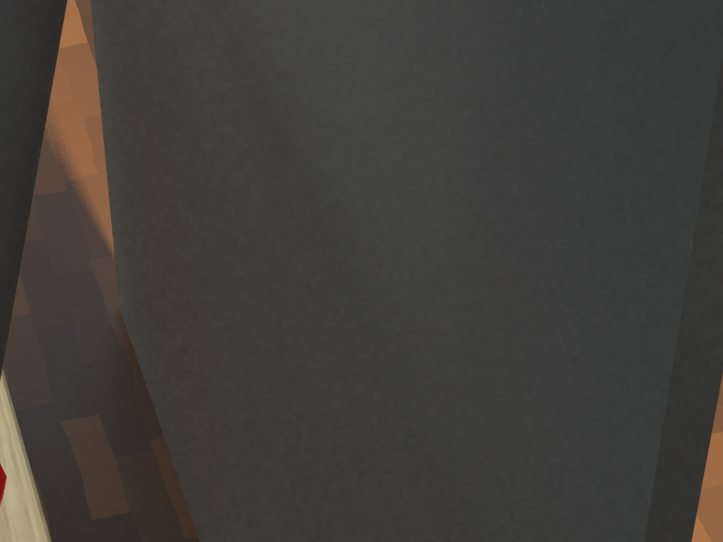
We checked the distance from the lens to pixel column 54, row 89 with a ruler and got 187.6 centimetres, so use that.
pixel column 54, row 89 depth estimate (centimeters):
187.6
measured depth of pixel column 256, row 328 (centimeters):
114.1
